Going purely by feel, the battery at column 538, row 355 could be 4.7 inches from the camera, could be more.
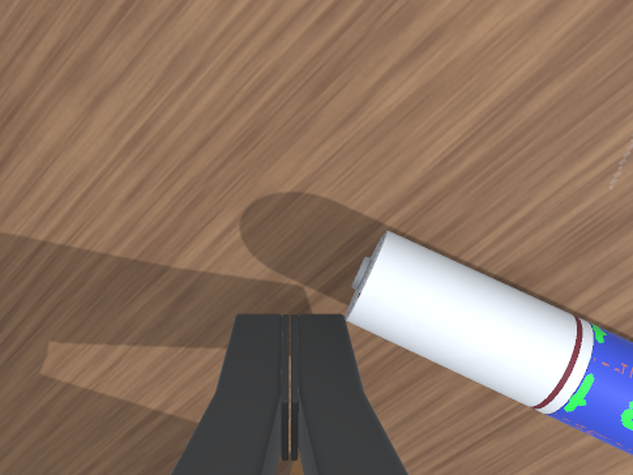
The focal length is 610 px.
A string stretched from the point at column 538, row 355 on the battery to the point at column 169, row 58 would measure 3.4 inches.
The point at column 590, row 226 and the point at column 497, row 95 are 1.1 inches apart.
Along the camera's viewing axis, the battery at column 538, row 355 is 4 inches out.
